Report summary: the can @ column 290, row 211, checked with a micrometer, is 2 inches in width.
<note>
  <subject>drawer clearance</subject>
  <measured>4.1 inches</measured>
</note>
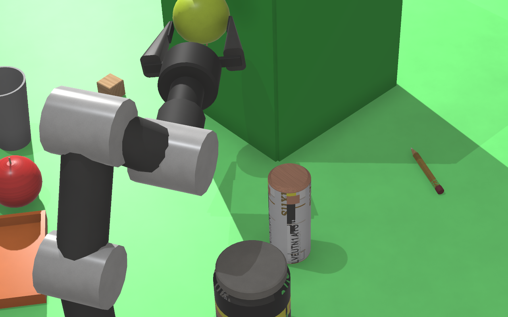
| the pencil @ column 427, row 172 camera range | 56.4 inches |
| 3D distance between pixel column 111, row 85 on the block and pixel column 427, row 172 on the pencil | 19.2 inches |
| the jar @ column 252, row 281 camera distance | 44.5 inches |
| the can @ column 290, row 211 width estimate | 2 inches |
